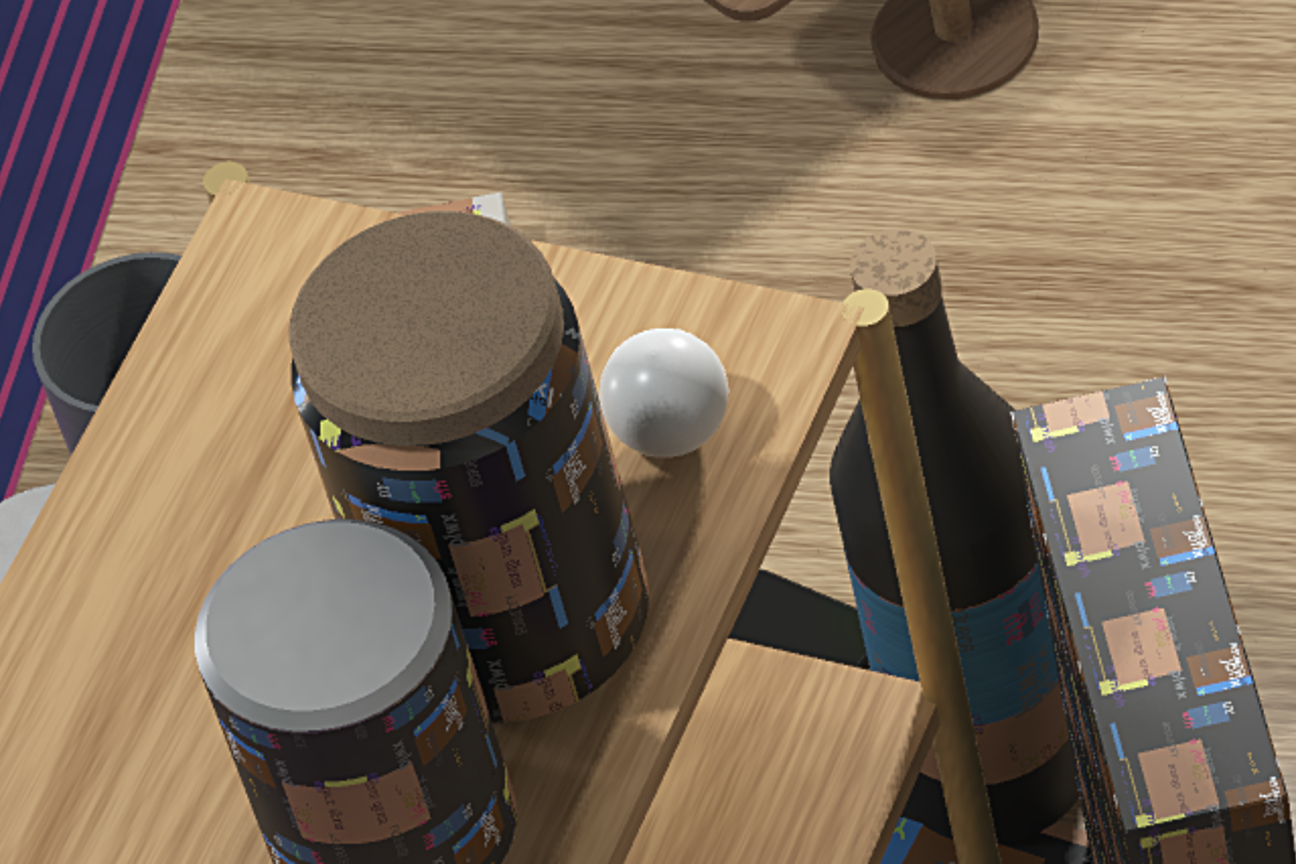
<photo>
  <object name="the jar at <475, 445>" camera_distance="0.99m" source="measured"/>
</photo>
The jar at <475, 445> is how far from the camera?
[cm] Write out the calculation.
Depth = 99.0 cm, as given
No estimate is needed, so the answer is 99.0 cm.
